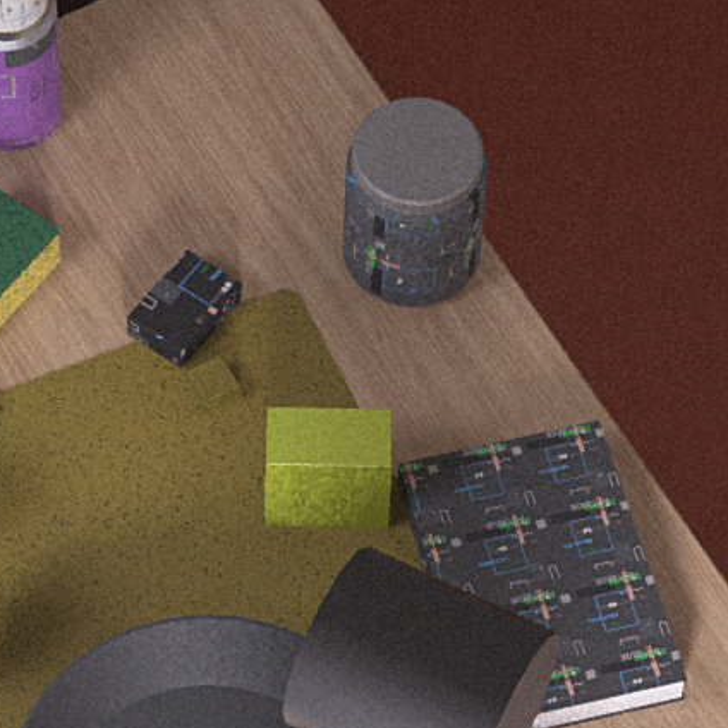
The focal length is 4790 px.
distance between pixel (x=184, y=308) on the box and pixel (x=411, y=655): 0.89 meters
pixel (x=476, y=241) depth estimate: 3.07 meters
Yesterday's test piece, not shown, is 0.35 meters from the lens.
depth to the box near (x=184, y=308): 3.06 meters
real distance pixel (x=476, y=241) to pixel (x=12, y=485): 0.34 meters
